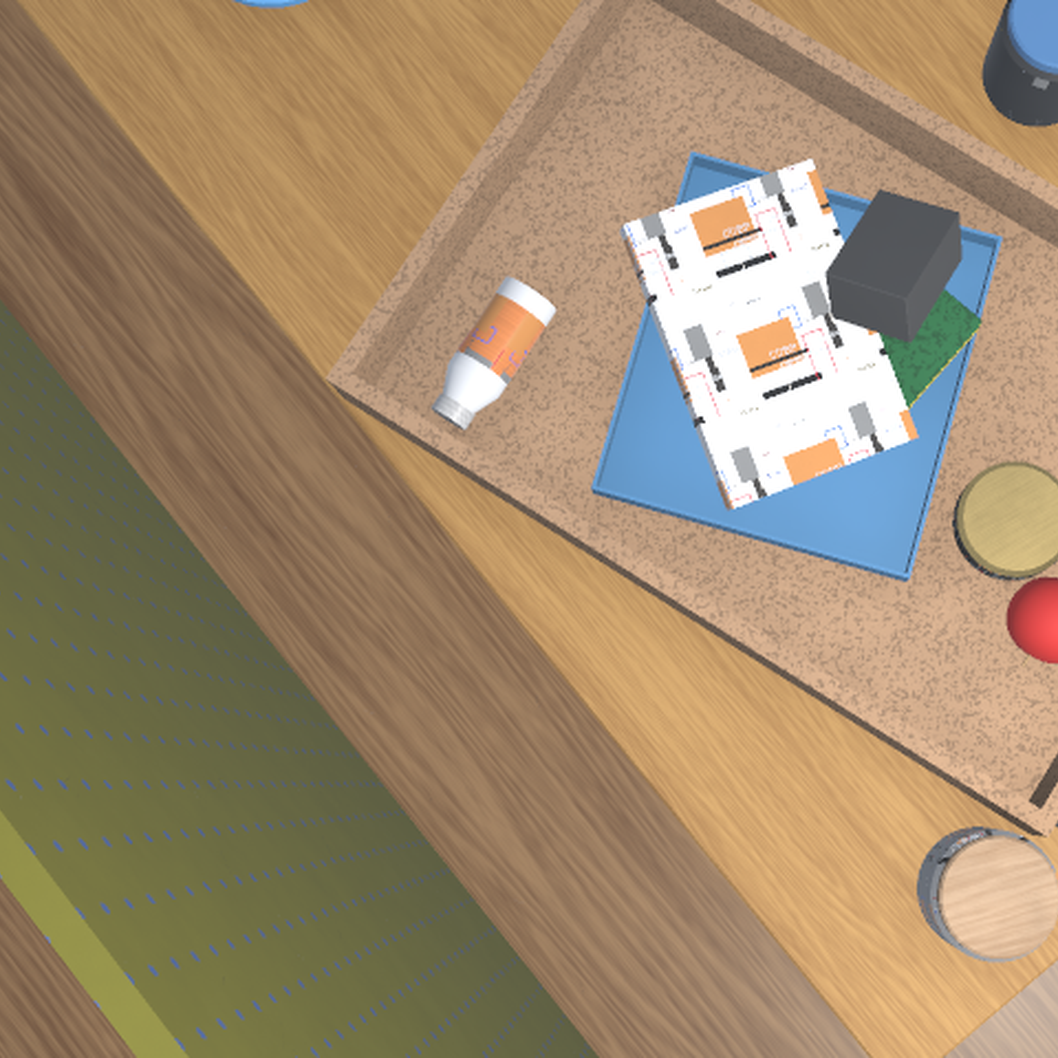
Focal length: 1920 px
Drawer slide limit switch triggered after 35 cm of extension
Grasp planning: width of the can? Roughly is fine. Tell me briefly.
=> About 9 cm across.
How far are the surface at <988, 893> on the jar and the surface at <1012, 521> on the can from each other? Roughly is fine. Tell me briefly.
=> About 27 cm, straight-line.
